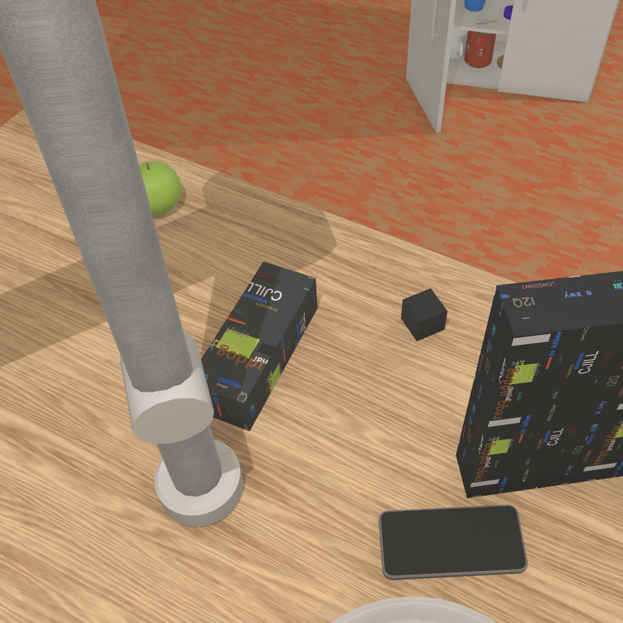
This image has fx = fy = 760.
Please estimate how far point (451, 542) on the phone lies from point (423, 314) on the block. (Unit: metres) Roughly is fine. 0.26
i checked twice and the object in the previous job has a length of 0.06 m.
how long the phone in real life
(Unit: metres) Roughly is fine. 0.14
